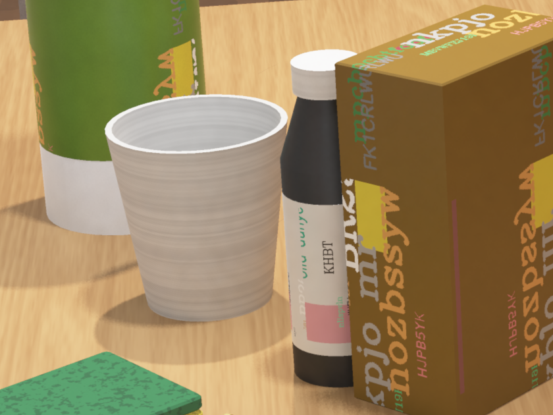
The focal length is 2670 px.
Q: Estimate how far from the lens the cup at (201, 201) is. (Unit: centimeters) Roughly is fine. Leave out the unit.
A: 121
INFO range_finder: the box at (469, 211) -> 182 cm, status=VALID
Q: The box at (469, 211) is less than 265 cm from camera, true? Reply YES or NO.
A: YES.
